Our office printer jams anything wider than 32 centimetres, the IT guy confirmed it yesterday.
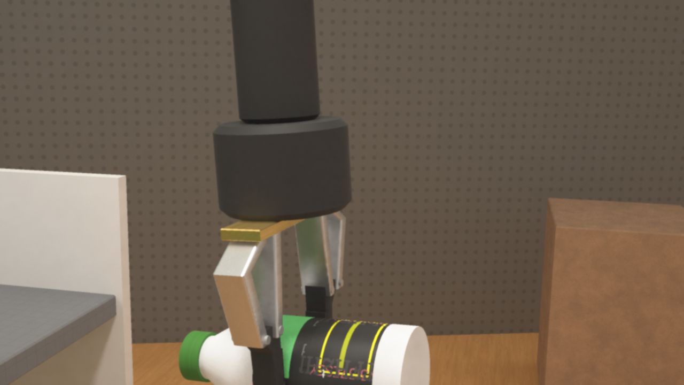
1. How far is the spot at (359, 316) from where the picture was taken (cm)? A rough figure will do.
309 centimetres.
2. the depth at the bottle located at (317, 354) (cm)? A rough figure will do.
40 centimetres.
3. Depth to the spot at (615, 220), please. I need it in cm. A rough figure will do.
238 centimetres.
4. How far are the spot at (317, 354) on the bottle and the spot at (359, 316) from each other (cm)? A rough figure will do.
272 centimetres.
